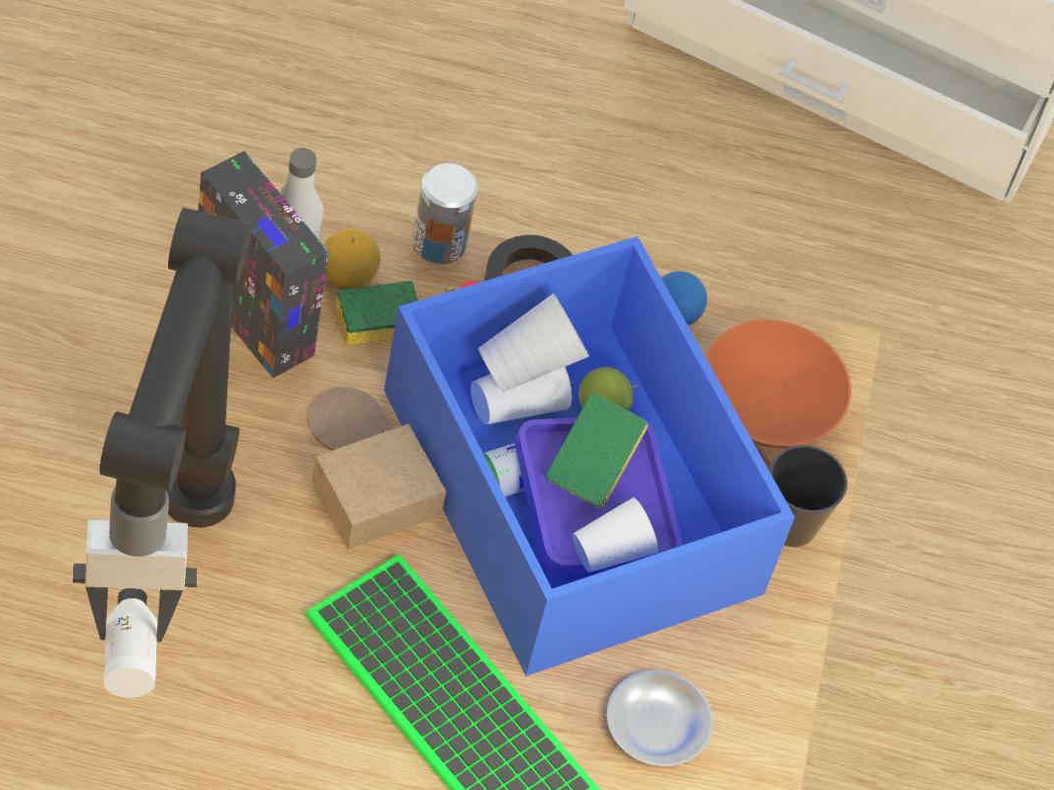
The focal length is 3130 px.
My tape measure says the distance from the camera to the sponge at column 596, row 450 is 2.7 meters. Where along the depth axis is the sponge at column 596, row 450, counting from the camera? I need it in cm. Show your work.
Depth ≈ 270.0 cm, as given
So the depth is 270.0 cm.
